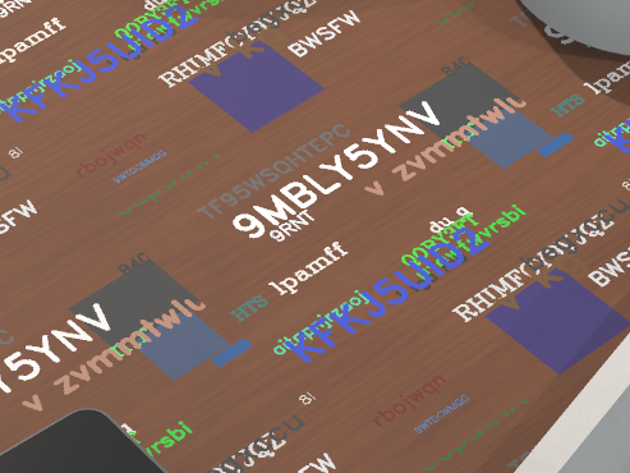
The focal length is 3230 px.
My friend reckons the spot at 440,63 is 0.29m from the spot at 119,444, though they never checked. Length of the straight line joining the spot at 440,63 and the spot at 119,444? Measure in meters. 0.225
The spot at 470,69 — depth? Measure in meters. 1.196
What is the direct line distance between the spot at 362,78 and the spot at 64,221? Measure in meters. 0.131
